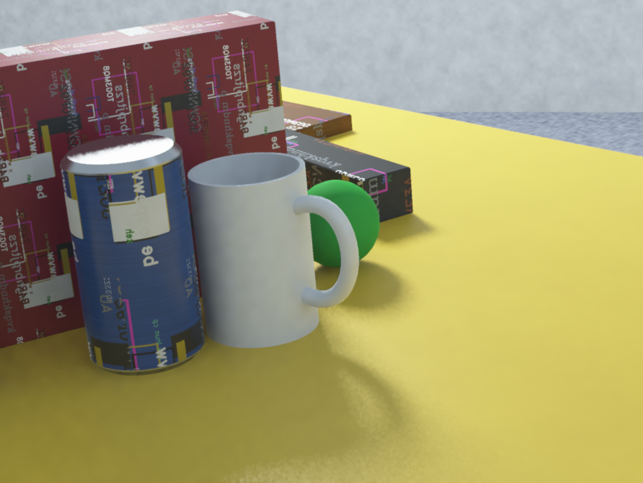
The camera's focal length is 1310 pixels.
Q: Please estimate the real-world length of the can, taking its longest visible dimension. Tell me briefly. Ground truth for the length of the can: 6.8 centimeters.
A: 6.8 centimeters.
